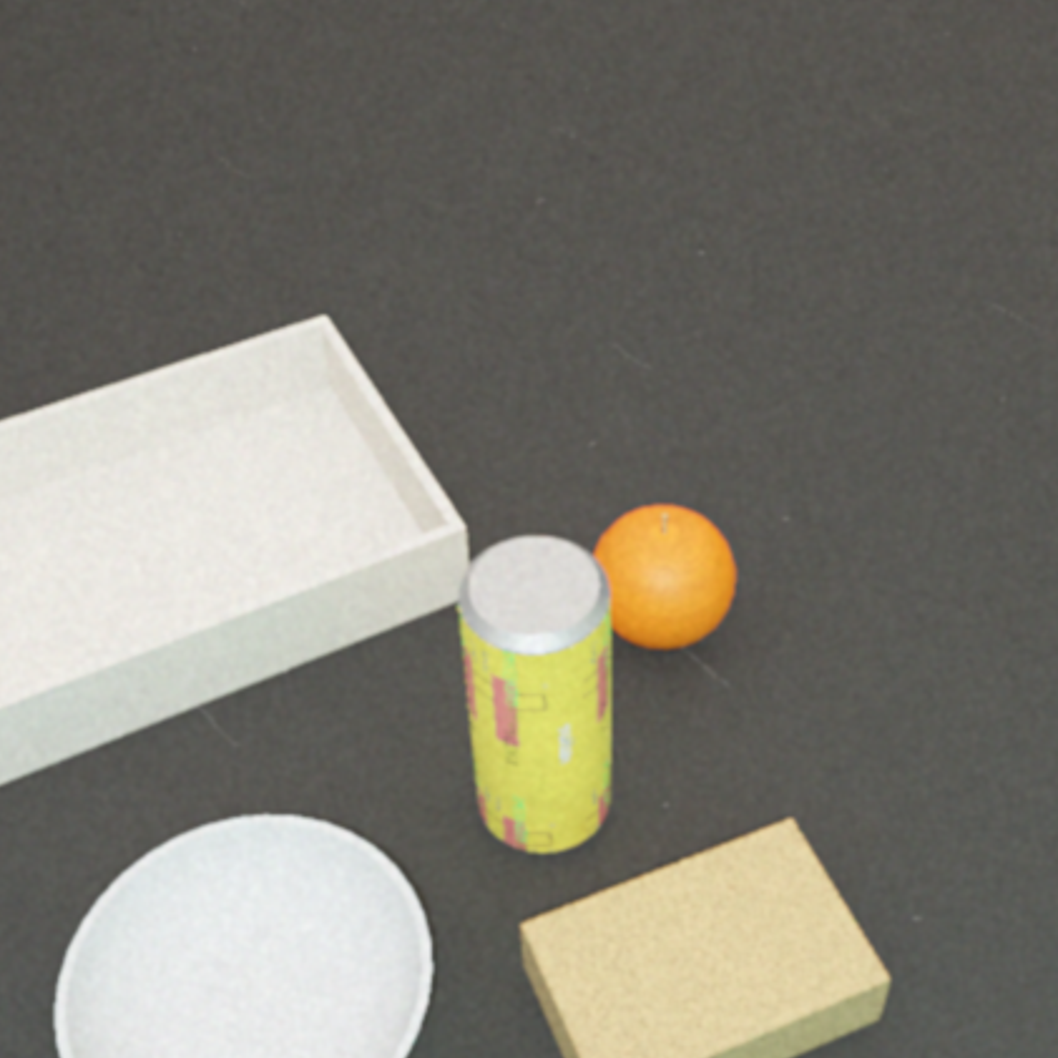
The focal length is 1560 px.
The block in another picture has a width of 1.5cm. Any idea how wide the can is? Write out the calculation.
Depth ~ 55.7 cm
Endpoints: (468, 694), (609, 694)
Apparent size = 609 - 468 = 141 px
Real size = depth * apparent size / focal length = 55.7 * 141 / 1560 = 5.0 cm
